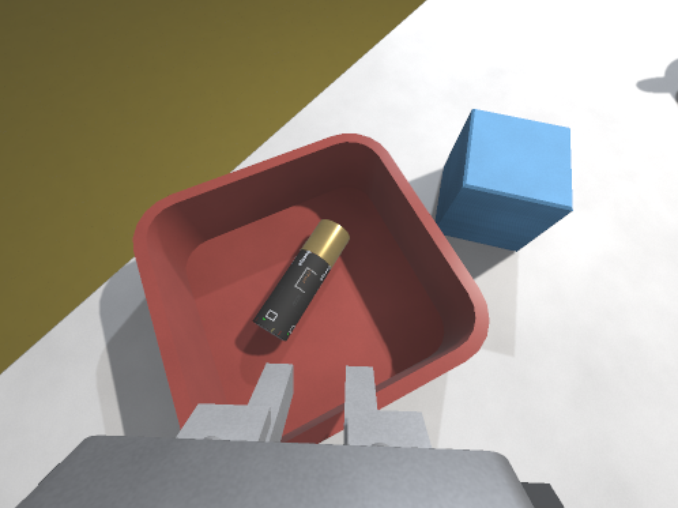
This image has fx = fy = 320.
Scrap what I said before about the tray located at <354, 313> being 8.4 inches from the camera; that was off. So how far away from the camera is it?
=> about 7.3 inches
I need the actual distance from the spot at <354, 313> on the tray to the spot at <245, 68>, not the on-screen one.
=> about 64.7 inches
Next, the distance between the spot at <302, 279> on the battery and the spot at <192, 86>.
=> about 63.6 inches
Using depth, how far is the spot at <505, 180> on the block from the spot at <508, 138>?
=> about 1.1 inches
